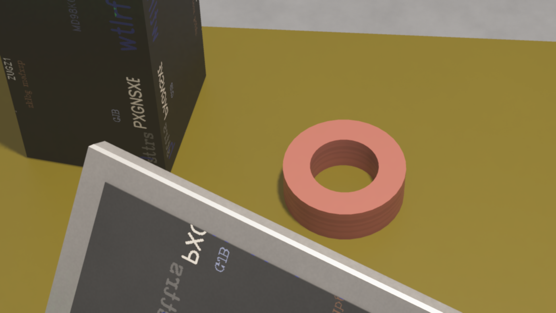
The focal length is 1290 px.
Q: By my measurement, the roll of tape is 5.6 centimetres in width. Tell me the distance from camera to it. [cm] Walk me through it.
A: Real size: about 5.6 cm (your figure)
Edge pixels: (283, 179), (404, 179)
Size in the image = 404 - 283 = 121 px
Distance = focal length * real size / size in the image = 1290 * 5.6 / 121 = 59.7 cm
